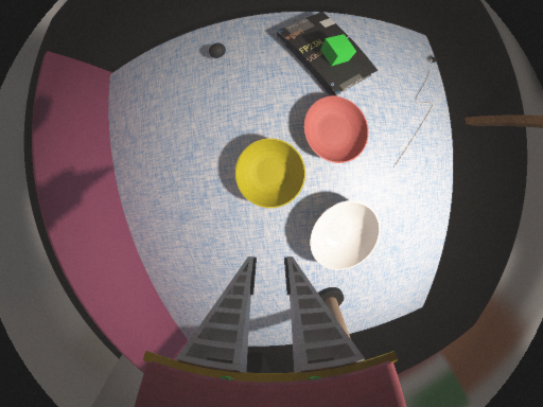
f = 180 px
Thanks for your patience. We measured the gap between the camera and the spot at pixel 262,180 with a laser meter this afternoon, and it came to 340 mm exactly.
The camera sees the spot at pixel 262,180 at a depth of 340 mm.
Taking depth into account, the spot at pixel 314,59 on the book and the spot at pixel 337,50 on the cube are 52 mm apart.
